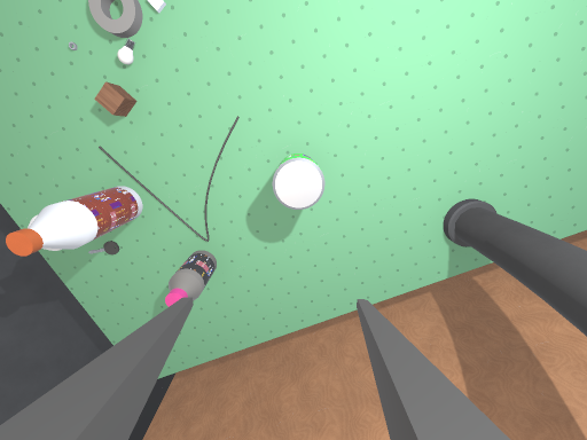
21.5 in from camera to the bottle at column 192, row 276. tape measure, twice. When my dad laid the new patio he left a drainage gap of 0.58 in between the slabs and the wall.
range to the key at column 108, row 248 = 25.6 in.
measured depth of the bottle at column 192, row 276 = 21.5 in.
